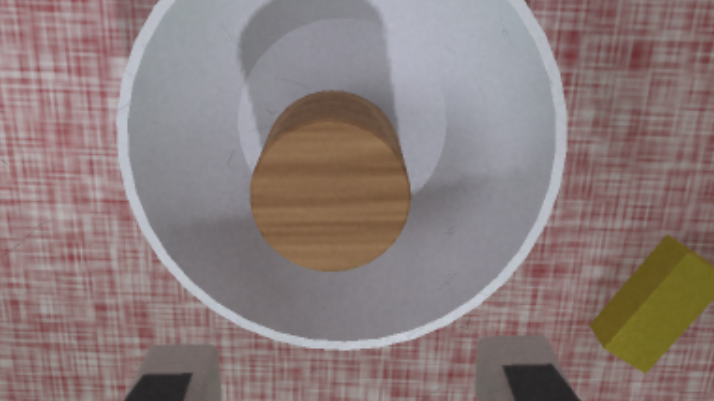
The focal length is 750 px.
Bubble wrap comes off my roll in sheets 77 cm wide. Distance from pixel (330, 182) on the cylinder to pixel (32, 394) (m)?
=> Straight line: 0.155 metres.
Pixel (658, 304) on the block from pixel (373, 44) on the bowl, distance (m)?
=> 0.125 metres or so.
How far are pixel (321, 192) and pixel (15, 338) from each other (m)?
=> Straight line: 0.14 metres.
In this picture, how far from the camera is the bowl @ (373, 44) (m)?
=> Roughly 0.23 metres from the viewpoint.
